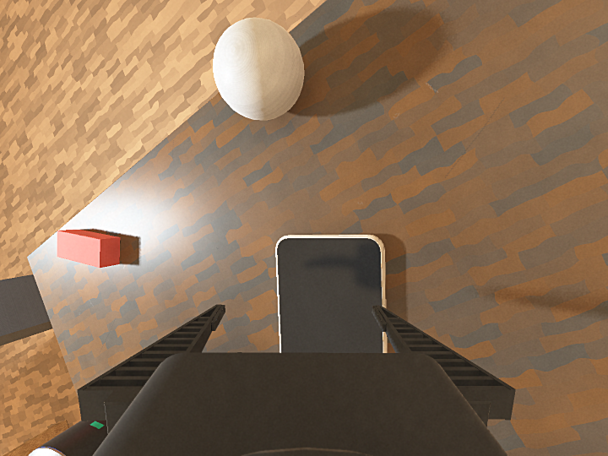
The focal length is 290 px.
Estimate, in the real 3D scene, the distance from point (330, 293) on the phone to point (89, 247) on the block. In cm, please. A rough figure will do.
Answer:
Around 23 centimetres
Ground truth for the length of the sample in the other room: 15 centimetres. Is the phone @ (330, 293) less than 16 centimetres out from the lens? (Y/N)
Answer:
N
